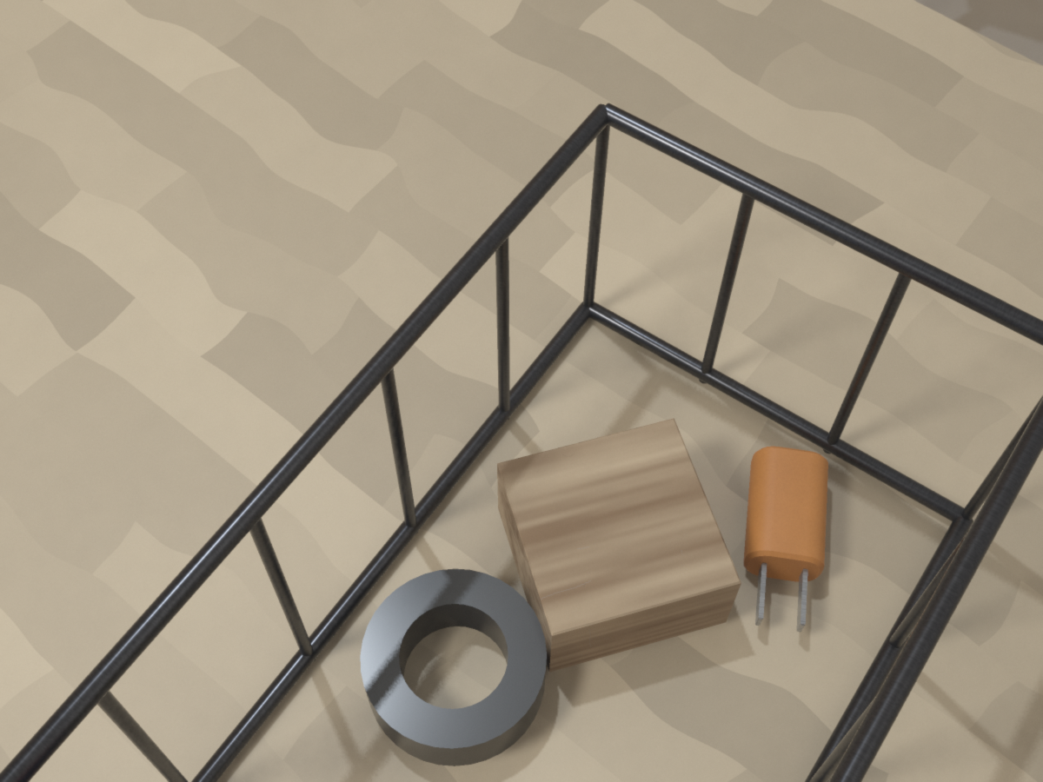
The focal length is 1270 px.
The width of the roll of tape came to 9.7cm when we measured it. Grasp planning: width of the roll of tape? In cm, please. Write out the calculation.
Actual span ≈ 9.7 cm (your figure)
There's nothing to calculate: the width is 9.7 cm.
